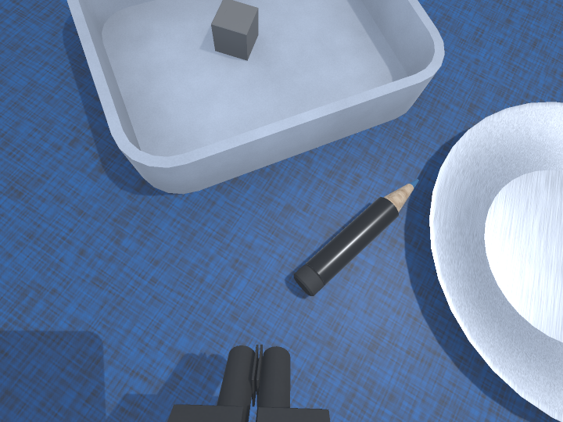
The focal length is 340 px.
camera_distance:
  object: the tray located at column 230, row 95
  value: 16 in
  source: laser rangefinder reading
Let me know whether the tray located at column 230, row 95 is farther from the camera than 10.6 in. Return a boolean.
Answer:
true
